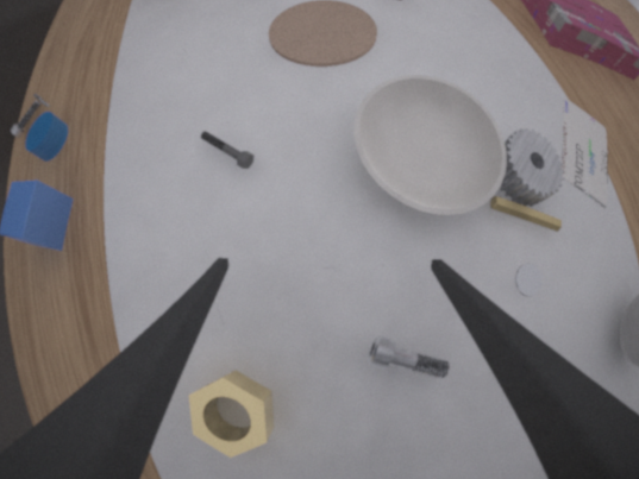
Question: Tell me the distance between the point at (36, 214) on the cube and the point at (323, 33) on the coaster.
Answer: 0.245 m

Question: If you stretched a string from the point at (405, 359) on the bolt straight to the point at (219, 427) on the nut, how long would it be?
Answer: 0.102 m

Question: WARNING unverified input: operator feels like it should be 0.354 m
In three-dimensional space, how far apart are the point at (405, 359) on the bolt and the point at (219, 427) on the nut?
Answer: 0.102 m

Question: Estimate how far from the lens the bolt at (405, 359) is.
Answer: 0.135 m

